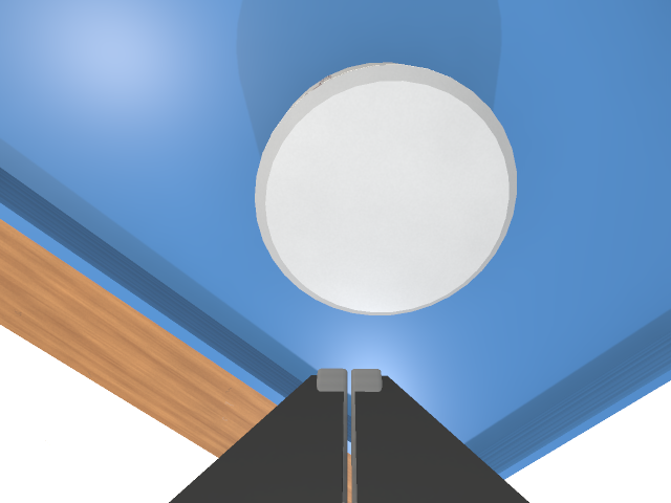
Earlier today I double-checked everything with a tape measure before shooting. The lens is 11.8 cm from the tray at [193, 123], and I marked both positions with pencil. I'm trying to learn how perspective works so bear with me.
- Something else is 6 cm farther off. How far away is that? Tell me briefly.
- Going by the figure you gave, it's 17.8 cm.
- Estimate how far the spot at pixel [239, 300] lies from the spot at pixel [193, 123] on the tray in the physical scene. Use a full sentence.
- Taking depth into account, the spot at pixel [193, 123] on the tray and the spot at pixel [239, 300] are 5.9 cm apart.
